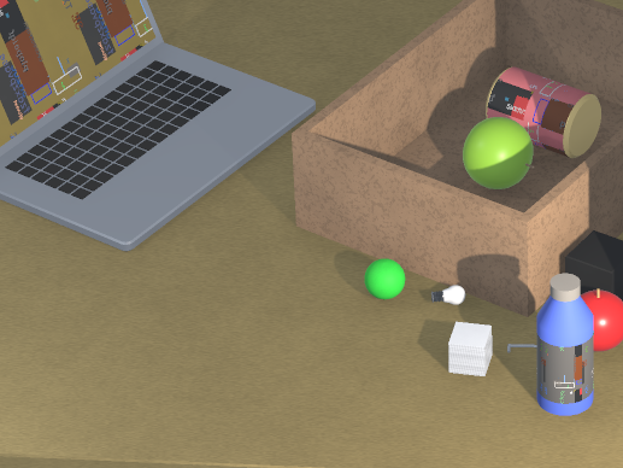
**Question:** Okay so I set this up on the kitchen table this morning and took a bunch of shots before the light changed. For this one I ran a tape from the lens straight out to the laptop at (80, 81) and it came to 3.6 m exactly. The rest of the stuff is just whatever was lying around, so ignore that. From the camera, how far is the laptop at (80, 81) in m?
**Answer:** 3.6 m

